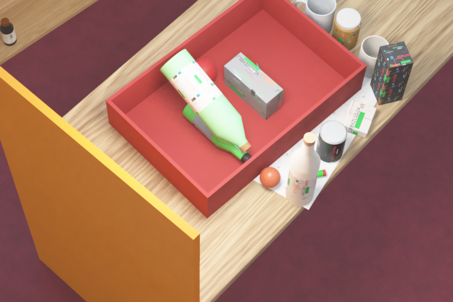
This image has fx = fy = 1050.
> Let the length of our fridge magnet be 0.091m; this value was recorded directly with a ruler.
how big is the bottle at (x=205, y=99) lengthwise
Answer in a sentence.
It measures roughly 0.31m.
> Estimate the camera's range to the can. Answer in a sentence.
I'd say 2.78m.
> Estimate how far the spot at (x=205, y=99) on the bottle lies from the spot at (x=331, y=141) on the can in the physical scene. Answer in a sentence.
It comes to 0.35m.
